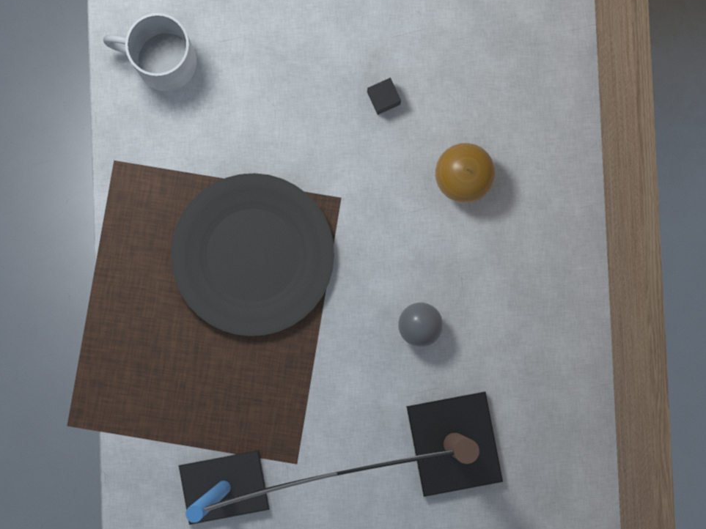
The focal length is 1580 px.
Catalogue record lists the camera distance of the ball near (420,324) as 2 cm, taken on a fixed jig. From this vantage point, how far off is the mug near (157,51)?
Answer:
2.12 meters
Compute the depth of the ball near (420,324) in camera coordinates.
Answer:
2 cm can't be right. It looks like about 2.04 meters.
